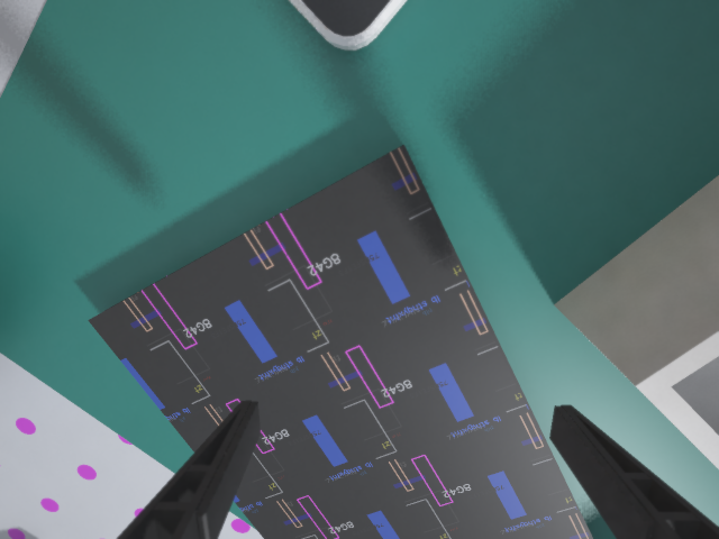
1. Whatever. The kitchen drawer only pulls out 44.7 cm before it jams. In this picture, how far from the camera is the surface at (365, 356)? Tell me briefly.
Somewhere near 13.5 cm.
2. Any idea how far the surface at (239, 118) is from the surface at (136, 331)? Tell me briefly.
Looks like 8.7 cm.
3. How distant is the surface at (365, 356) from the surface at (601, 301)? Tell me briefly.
It comes to 7.8 cm.
